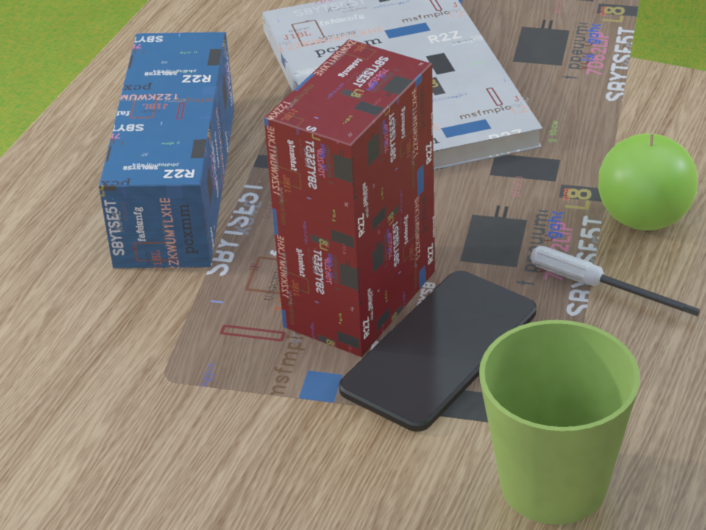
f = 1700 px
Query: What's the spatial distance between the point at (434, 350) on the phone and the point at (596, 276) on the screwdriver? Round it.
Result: ~13 centimetres
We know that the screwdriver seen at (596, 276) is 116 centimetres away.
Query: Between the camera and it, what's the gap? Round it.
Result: 116 centimetres from the camera.
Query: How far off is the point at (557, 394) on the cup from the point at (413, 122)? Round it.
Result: Straight line: 20 centimetres.
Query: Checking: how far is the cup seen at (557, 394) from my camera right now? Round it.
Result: The camera is 103 centimetres from the cup seen at (557, 394).
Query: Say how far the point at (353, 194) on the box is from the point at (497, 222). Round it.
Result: It comes to 22 centimetres.
